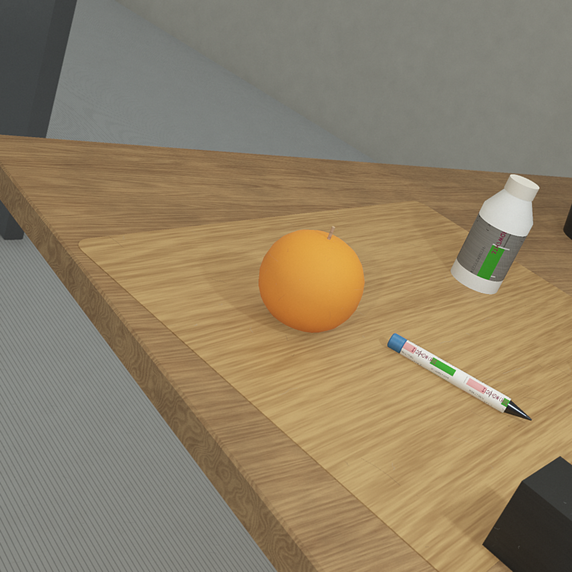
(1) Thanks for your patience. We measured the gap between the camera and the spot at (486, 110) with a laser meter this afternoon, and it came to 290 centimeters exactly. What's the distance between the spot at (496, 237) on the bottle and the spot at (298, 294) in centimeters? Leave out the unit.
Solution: 26
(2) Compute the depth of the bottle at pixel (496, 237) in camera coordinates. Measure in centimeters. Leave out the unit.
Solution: 72.3
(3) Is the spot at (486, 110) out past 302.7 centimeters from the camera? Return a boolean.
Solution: false
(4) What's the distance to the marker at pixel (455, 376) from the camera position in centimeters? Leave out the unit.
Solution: 57.6
